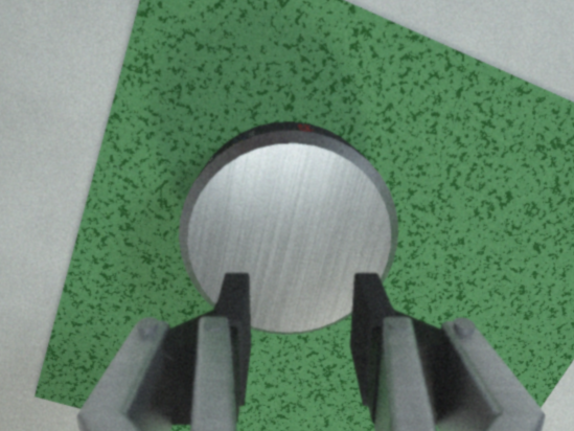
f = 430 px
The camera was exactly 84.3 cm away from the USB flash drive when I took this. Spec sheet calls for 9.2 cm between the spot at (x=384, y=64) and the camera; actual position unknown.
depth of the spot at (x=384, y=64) 17.5 cm
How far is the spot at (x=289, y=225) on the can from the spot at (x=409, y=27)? 9.5 cm
